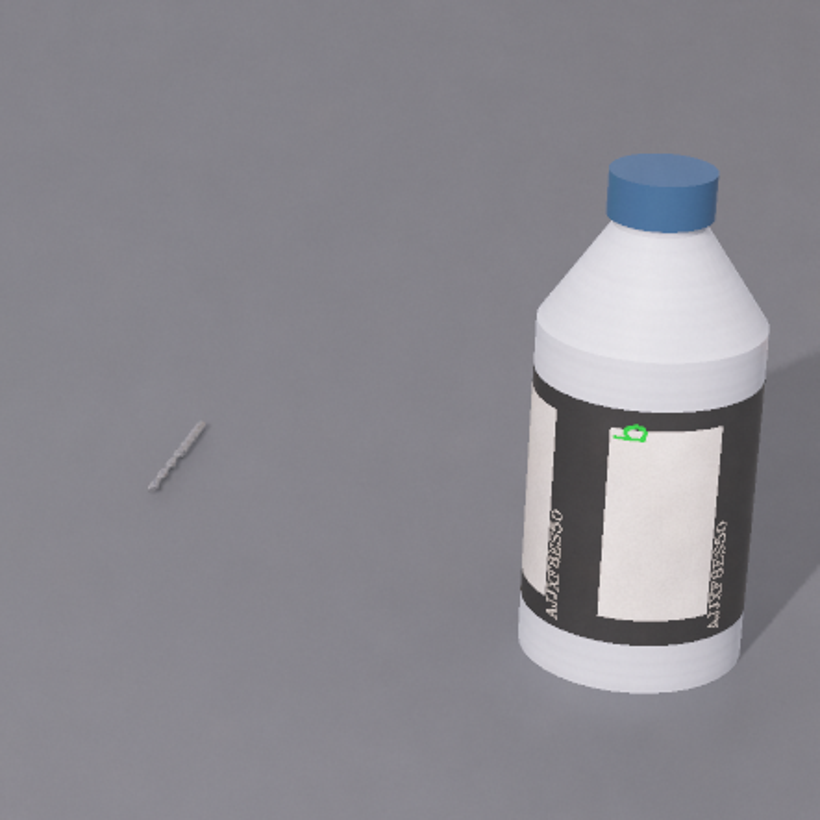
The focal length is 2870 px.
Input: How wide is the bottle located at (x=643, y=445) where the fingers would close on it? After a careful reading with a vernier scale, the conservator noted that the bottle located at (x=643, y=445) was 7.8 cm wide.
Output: 7.8 cm
